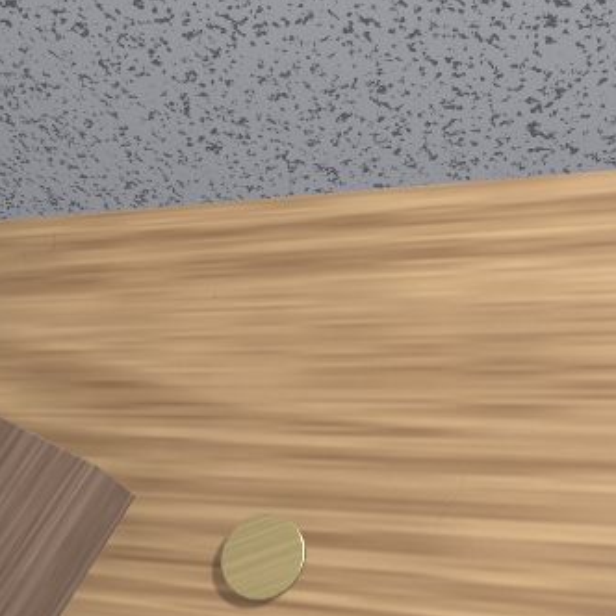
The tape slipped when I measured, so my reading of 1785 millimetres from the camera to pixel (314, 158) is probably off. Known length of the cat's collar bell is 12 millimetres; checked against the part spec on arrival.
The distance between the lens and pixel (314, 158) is 768 millimetres.
